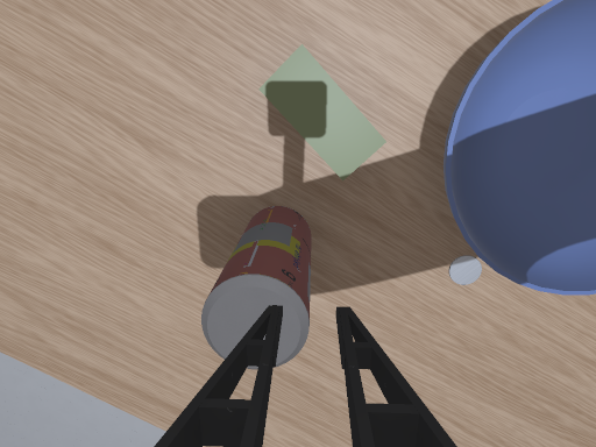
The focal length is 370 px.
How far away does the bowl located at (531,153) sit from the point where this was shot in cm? 27.5 centimeters.
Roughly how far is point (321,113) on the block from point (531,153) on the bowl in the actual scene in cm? Roughly 15.8 centimeters.
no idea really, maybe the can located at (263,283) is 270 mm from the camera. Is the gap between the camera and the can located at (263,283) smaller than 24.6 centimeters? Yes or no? Yes.
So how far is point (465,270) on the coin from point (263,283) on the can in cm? It's about 20.3 centimeters.
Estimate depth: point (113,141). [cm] About 28.9 centimeters.
